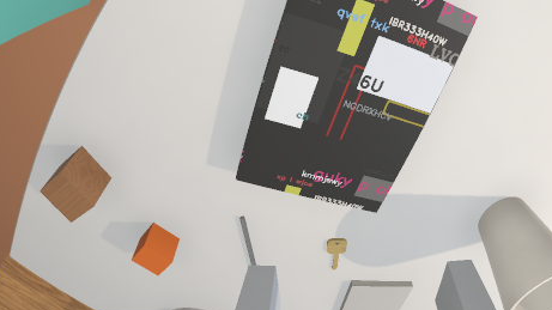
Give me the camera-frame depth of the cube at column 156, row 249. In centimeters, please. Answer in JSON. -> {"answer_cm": 32.6}
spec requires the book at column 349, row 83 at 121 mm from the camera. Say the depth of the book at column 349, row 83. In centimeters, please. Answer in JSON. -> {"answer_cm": 23.7}
